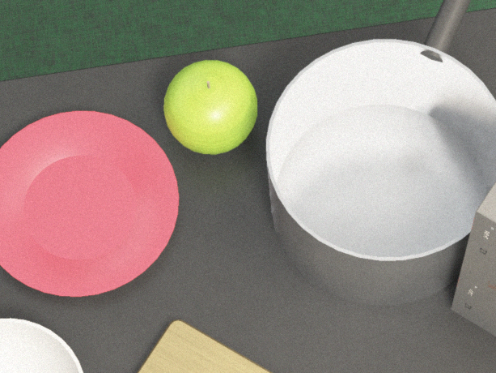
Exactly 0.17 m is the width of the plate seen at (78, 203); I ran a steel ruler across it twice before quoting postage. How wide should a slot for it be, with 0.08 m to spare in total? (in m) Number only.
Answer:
0.25
